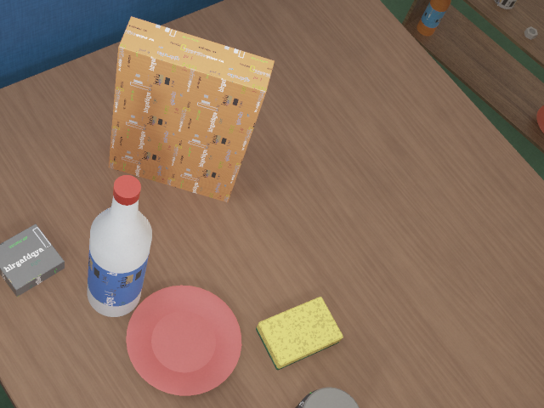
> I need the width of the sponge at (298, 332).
Around 73 mm across.
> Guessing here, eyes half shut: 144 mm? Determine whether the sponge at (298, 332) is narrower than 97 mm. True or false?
True.
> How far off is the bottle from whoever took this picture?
Roughly 969 mm.
